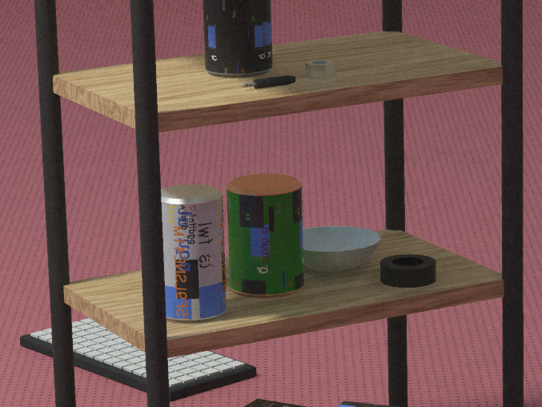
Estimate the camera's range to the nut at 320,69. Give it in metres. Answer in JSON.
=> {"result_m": 2.43}
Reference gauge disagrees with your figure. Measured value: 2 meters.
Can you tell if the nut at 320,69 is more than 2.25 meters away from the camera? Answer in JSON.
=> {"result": false}
